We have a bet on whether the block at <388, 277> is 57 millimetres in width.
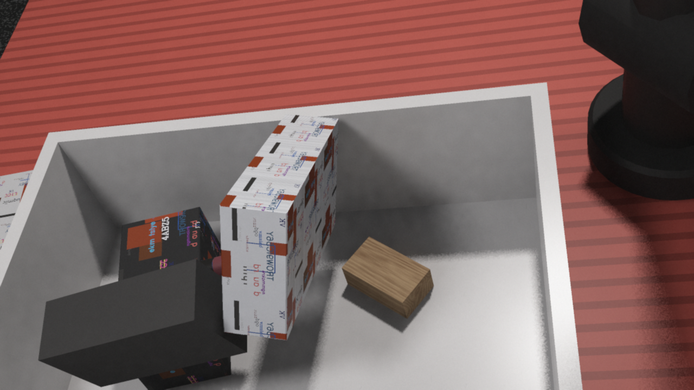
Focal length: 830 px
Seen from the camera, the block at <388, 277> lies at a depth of 633 millimetres.
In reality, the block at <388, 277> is 40 millimetres wide.
